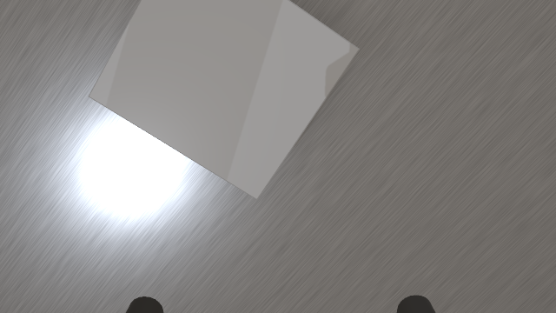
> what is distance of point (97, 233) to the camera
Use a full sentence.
The range from the camera to point (97, 233) is 398 mm.
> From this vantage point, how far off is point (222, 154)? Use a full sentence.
The distance between the lens and point (222, 154) is 300 mm.
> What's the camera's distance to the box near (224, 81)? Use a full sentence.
The distance from the camera to the box near (224, 81) is 287 mm.
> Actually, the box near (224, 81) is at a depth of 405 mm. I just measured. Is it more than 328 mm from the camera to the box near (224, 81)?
Yes.
